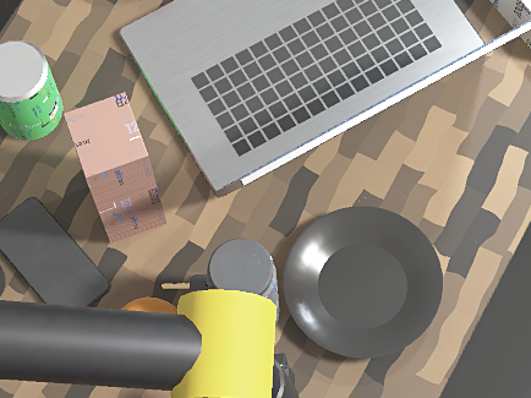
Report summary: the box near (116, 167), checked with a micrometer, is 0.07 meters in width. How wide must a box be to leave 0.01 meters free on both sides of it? That would be 0.09 meters.
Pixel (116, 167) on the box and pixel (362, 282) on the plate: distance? The distance from pixel (116, 167) on the box to pixel (362, 282) on the plate is 0.33 meters.
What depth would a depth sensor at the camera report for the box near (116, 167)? Measured from the camera, the box near (116, 167) is 1.57 meters away.
